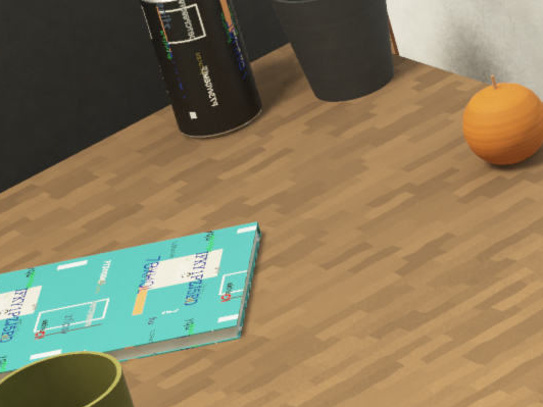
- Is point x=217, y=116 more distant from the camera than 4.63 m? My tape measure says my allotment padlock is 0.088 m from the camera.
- nope
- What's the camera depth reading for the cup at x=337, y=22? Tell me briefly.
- Depth: 2.82 m.
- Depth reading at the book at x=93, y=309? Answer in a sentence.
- It's 2.62 m away.
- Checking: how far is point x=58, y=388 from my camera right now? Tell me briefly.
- Estimated at 2.4 m.
